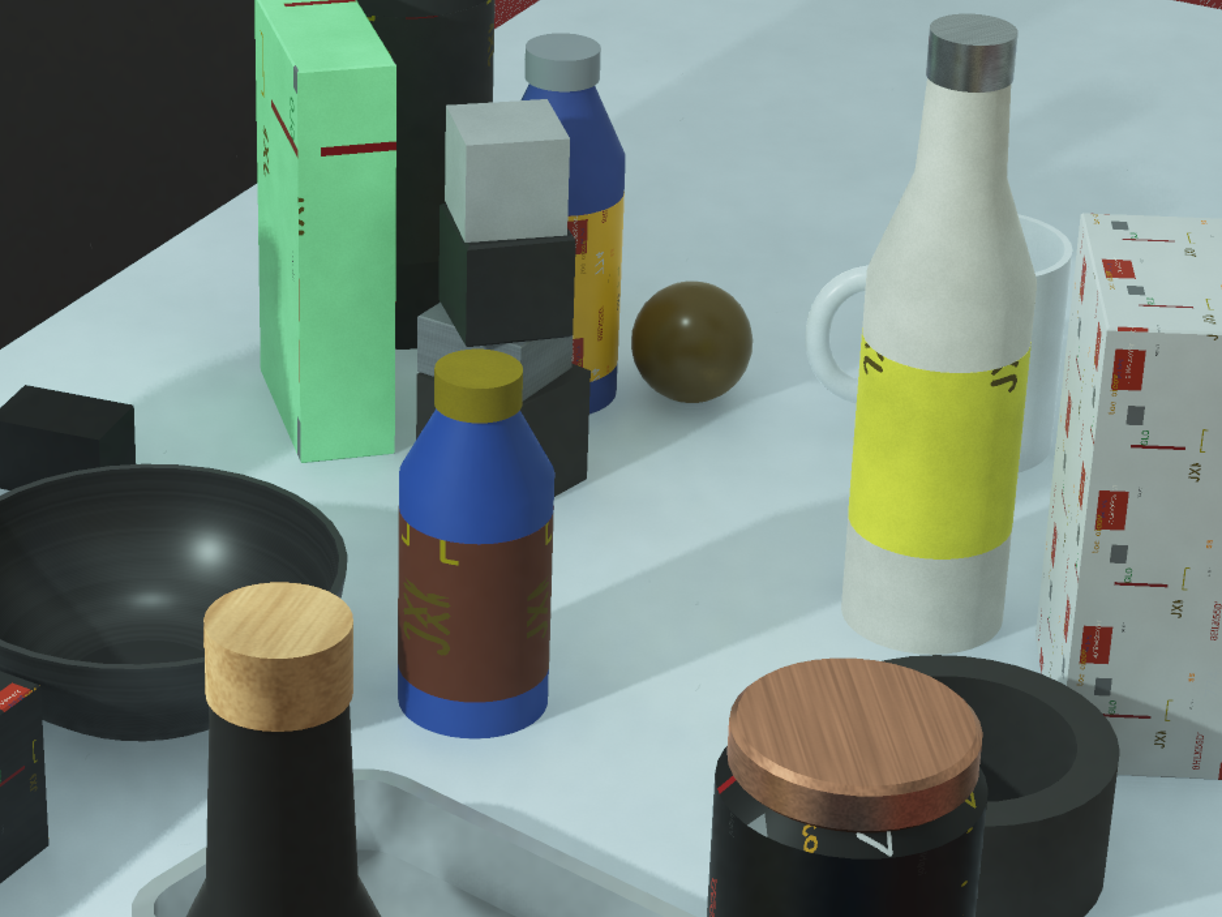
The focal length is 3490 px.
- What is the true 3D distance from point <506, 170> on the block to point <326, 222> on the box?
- 0.3 ft.
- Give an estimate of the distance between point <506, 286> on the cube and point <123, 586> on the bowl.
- 0.6 ft.
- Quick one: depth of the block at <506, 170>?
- 4.3 ft.
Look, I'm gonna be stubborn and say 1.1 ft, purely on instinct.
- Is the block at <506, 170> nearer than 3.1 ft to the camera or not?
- No.
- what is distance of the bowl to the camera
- 4.2 ft.
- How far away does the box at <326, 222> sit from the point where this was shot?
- 4.4 ft.
